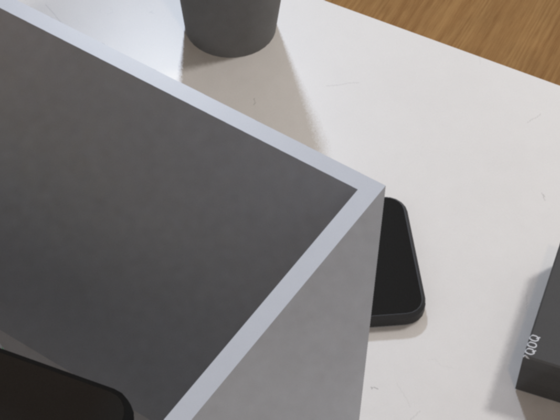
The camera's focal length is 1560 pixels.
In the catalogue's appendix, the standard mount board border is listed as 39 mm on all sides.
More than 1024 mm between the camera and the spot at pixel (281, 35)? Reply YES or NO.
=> NO
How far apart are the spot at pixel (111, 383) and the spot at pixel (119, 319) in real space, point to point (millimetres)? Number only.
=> 56
